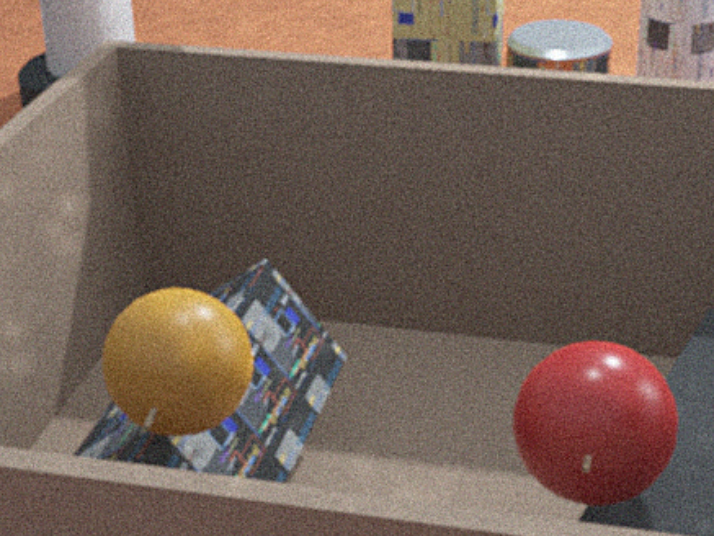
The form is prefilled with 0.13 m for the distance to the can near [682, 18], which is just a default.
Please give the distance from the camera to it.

Maybe 1.106 m.

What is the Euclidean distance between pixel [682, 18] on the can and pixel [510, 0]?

The distance is about 0.362 m.

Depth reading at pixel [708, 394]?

Looks like 0.697 m.

